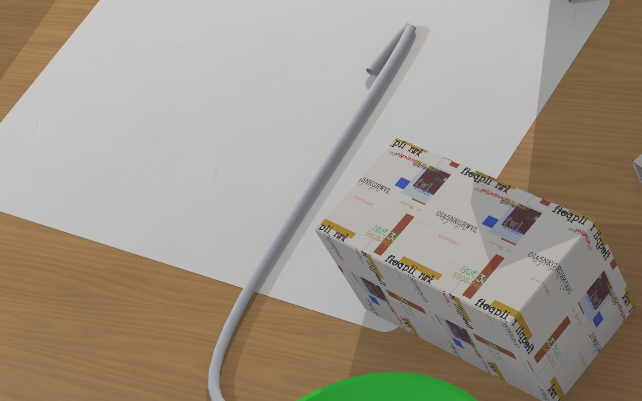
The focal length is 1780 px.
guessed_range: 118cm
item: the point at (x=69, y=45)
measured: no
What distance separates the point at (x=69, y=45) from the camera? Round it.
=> 119cm
